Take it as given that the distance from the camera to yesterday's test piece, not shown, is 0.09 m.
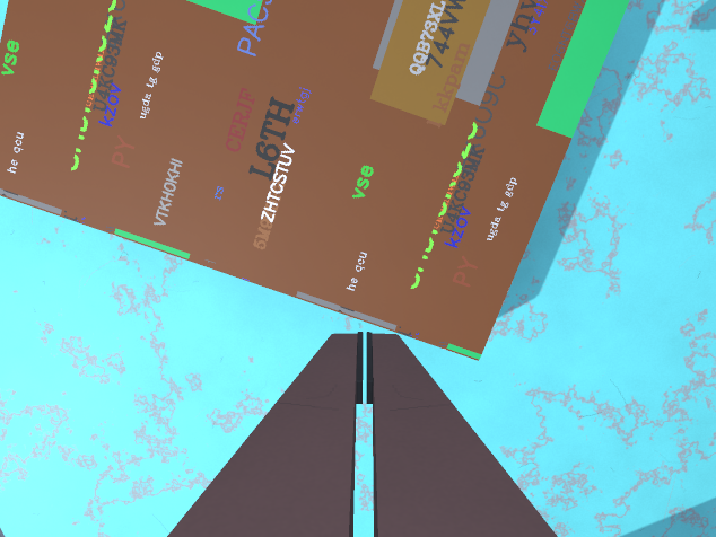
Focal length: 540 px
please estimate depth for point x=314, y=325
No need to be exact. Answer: Somewhere near 0.27 m.
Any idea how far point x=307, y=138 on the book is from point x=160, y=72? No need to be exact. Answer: It comes to 0.06 m.
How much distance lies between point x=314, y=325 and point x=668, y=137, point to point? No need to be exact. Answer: The distance is about 0.19 m.
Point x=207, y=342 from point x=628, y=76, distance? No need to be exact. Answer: Straight line: 0.24 m.
